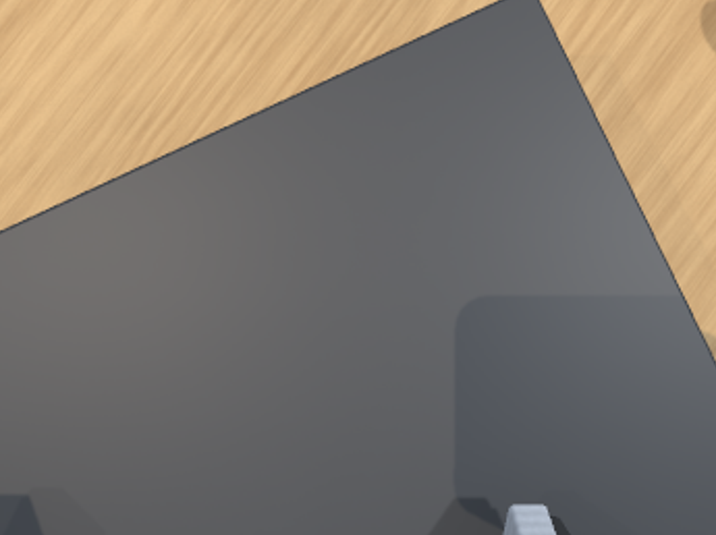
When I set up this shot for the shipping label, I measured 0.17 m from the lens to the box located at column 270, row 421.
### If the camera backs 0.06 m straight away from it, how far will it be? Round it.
0.23 m

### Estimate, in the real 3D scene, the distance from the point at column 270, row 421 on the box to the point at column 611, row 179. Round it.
around 0.1 m

